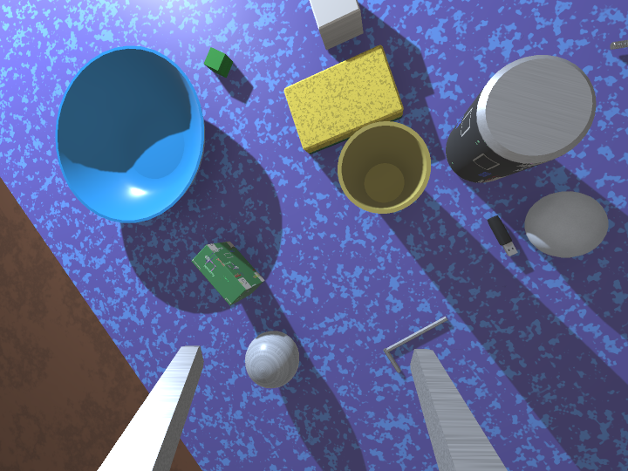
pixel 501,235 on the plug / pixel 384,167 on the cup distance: 129 millimeters
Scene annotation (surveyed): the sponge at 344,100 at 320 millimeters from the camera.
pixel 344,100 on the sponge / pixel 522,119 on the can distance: 166 millimeters
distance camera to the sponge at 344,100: 320 millimeters
